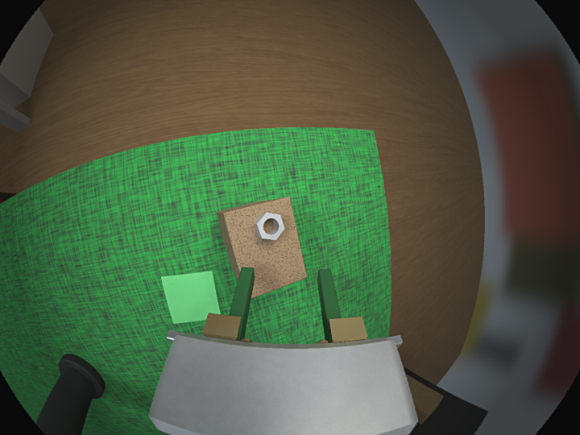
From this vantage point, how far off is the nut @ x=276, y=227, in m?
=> 0.157
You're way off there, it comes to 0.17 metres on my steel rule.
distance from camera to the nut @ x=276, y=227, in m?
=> 0.17
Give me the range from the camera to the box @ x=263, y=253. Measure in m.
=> 0.172
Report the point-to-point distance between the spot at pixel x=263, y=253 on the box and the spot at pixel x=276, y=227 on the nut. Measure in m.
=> 0.026
